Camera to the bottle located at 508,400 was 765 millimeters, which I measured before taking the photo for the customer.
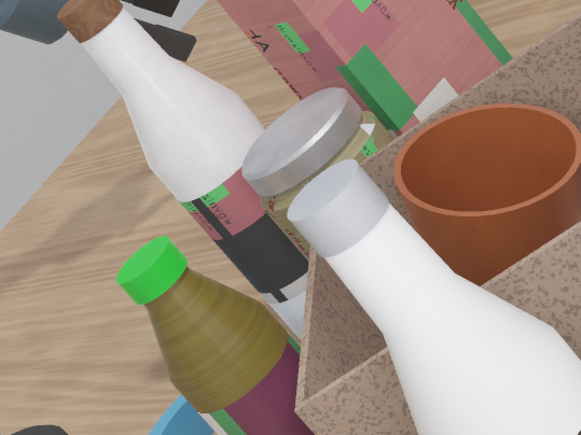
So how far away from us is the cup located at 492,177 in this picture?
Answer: about 980 millimeters
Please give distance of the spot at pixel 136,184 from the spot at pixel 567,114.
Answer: about 622 millimeters
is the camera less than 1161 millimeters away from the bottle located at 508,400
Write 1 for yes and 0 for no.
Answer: 1
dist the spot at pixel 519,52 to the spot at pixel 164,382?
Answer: about 256 millimeters
